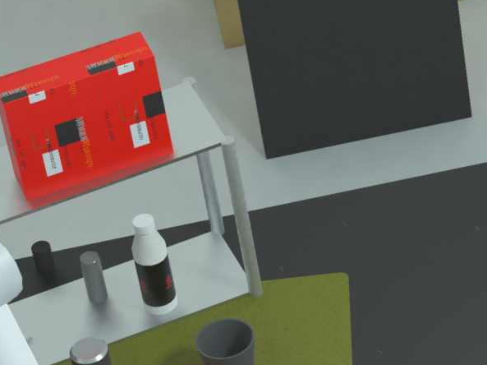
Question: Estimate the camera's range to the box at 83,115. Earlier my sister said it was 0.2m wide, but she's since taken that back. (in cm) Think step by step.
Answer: Physical size ≈ 21.9 cm
Edge pixels: (7, 140), (160, 91)
Size in pixels = √((160 − 7)² + (140 − 91)²) = 161 px
Focal length ≈ 3080 px
Distance = focal length × physical size / size in pixels = 3080 × 21.9 / 161 = 419.0 cm
